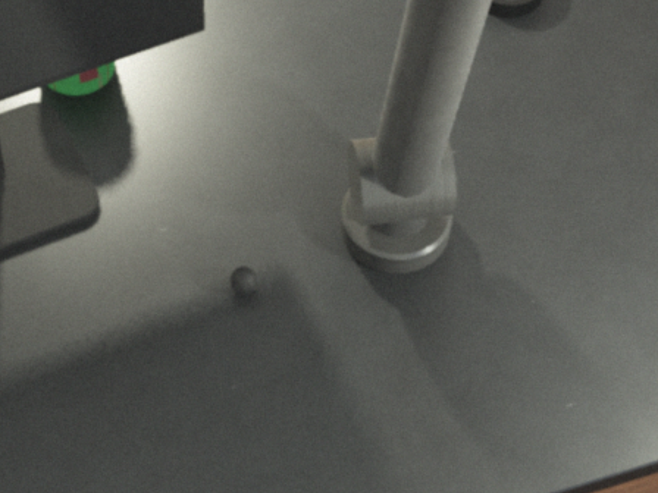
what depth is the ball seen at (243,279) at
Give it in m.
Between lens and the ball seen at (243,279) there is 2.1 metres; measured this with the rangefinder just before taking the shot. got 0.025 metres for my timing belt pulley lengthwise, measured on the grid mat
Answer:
2.1 metres
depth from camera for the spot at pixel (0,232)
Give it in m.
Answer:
2.14 metres
